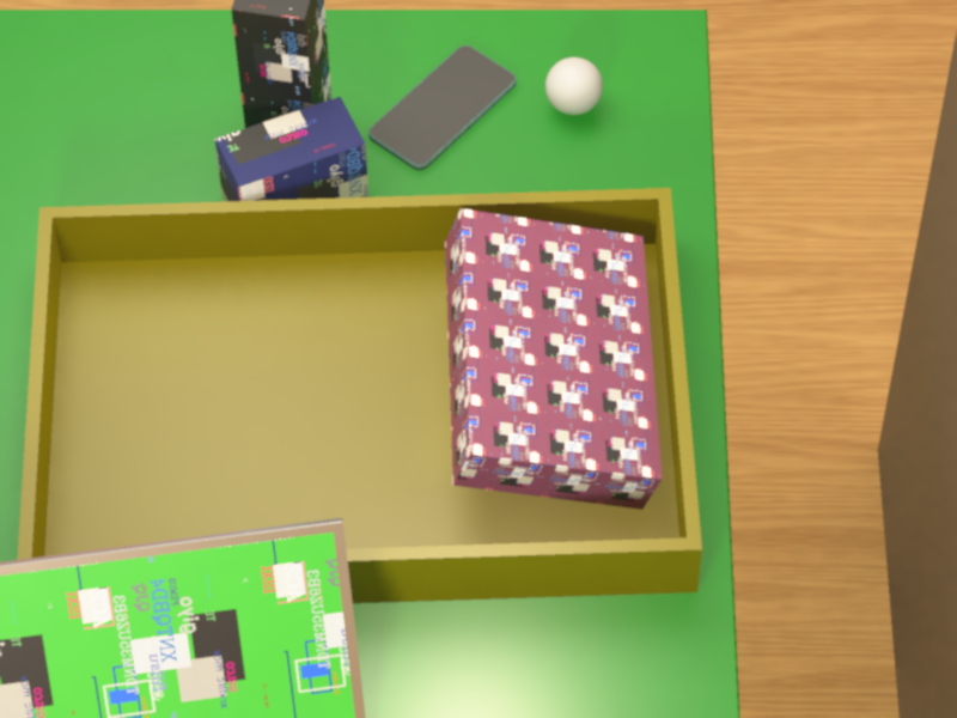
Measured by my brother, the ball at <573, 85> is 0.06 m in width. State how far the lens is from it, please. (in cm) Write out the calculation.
Physical size = 6.0 cm (as stated)
Endpoints: (554, 105), (594, 66)
Size in pixels = √((594 - 554)² + (105 - 66)²) = 56 px
Focal length ≈ 2990 px
Distance from the camera = focal length × physical size / size in pixels = 2990 × 6.0 / 56 = 320.4 cm
